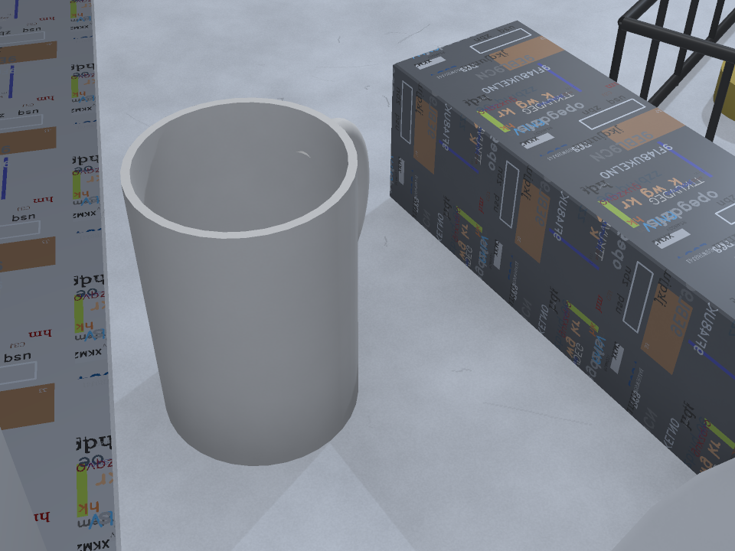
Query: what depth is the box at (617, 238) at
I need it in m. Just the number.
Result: 0.357
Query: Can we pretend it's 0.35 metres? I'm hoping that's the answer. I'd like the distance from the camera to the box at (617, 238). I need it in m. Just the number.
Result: 0.357
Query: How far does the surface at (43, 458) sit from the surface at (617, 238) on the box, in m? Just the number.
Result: 1.094
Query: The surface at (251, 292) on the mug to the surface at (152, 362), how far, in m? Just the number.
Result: 0.114
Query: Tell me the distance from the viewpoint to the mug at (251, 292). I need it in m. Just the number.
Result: 0.313
